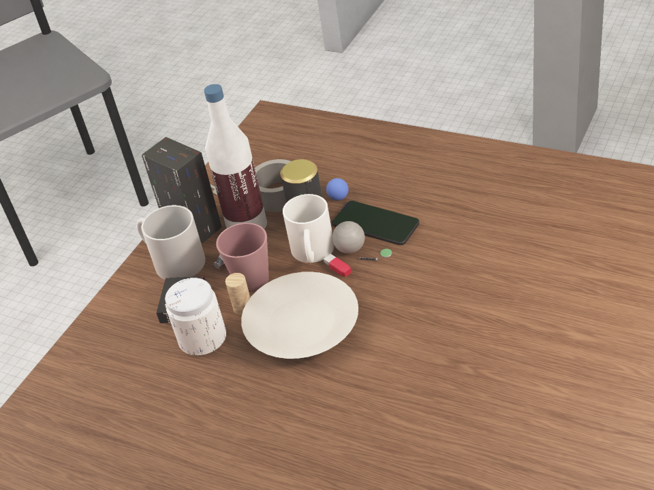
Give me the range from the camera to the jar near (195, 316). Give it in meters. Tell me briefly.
Somewhere near 1.53 m.
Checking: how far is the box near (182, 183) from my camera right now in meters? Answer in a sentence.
It's about 1.7 m away.
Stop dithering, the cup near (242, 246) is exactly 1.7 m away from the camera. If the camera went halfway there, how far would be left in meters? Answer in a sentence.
It works out to 0.85 m.
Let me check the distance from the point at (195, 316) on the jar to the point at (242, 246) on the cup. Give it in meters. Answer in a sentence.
I get 0.21 m.
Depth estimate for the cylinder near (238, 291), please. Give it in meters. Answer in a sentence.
The depth is 1.61 m.
